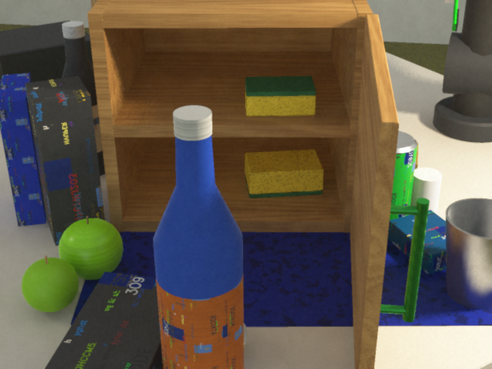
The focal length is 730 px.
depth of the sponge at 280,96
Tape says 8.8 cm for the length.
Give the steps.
Real size ≈ 8.8 cm (your figure)
Edges: (245, 96), (315, 95)
Size in pixels = √((315 − 245)² + (96 − 95)²) = 70 px
Distance = focal length × real size ÷ size in pixels = 730 × 8.8 ÷ 70 = 91.8 cm
